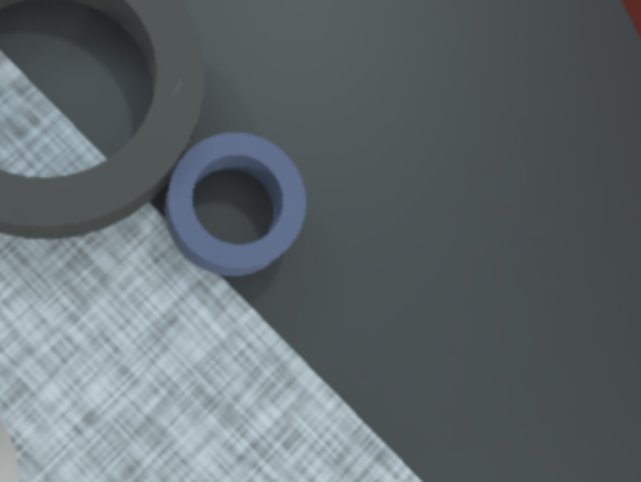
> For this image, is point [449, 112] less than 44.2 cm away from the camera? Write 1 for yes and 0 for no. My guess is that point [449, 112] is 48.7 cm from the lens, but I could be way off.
1
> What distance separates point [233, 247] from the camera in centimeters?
It's about 30.4 cm away.
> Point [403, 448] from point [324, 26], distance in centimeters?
Approximately 16.2 cm.
